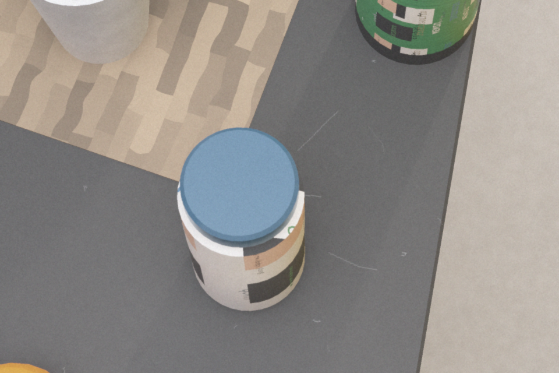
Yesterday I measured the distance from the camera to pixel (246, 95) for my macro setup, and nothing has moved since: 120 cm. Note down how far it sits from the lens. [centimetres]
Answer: Depth: 120 cm.
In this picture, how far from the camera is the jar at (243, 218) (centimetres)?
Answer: Depth: 99.3 cm.
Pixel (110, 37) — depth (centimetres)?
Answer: 115.3 cm.
